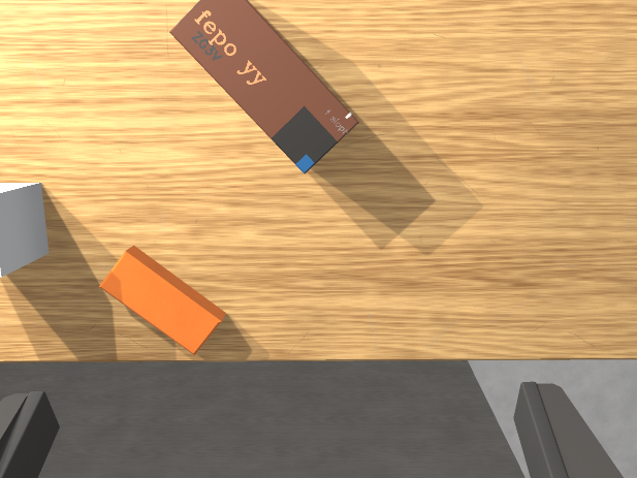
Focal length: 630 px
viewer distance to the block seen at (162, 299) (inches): 15
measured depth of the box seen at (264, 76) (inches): 13
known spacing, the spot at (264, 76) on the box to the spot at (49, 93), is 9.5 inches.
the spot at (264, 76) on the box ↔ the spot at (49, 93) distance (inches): 9.5
